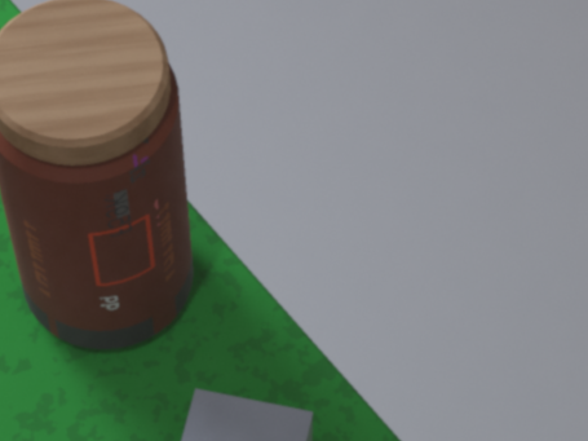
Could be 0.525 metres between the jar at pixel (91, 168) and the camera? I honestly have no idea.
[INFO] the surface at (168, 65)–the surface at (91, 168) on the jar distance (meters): 0.045
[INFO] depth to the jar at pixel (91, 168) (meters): 0.677
